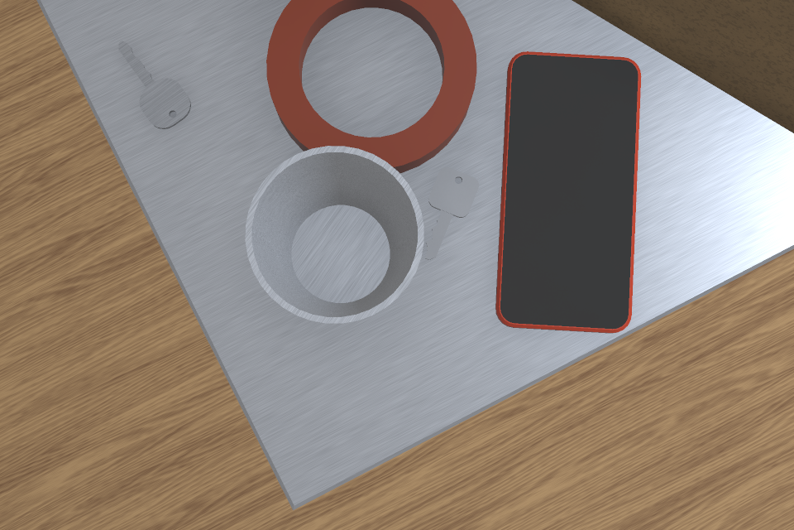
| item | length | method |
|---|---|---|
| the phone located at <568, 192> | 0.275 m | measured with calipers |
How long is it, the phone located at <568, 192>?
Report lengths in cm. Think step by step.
Real size = 27.5 cm, as given
Answer: 27.5 cm
